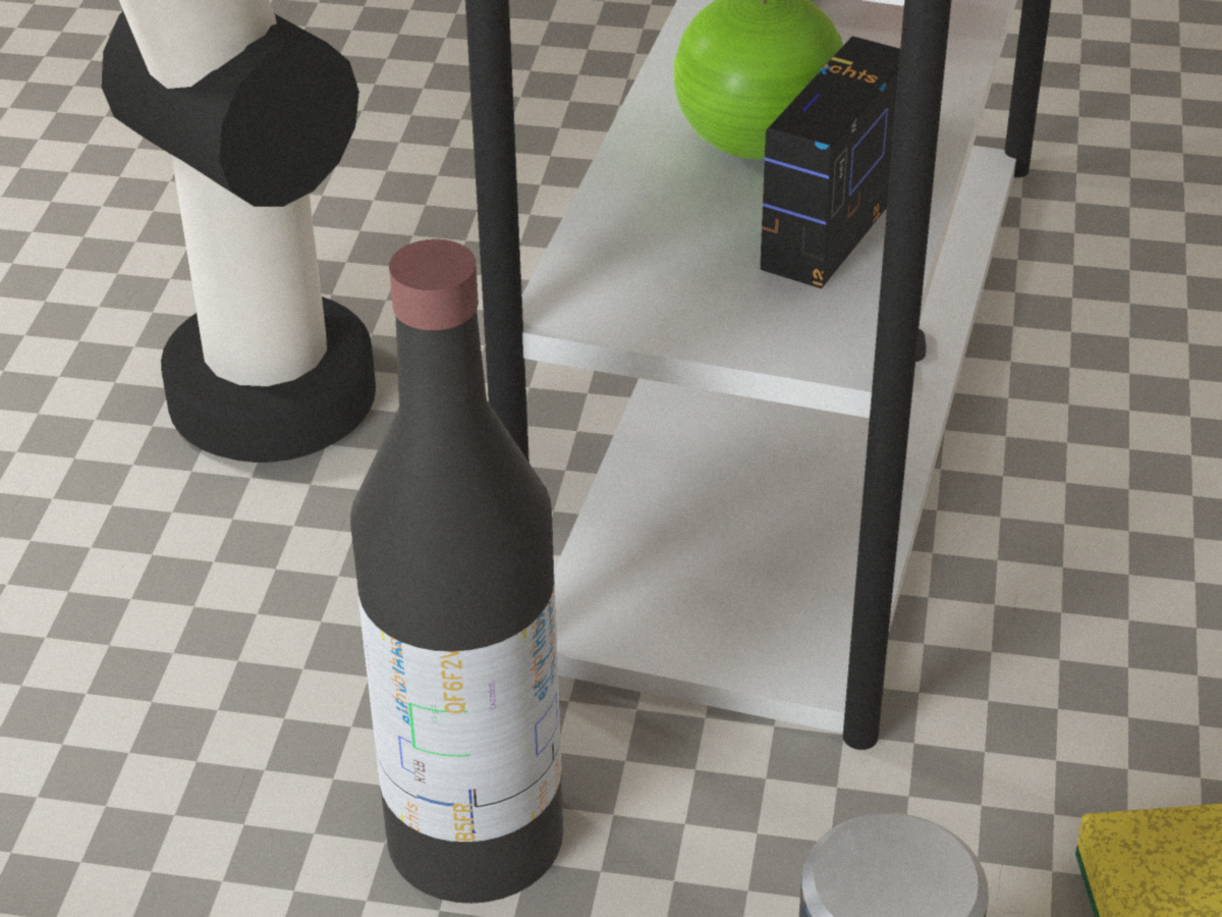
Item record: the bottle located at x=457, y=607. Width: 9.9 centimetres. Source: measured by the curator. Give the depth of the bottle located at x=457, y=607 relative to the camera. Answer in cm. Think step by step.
Physical size ≈ 9.9 cm, as given
Endpoints: (356, 577), (553, 565)
Size in the image = sqrt((553 - 356)^2 + (577 - 565)^2) = 197 px
Focal length ≈ 2280 px
Distance from the camera = focal length * physical size / size in the image = 2280 * 9.9 / 197 = 114.6 cm
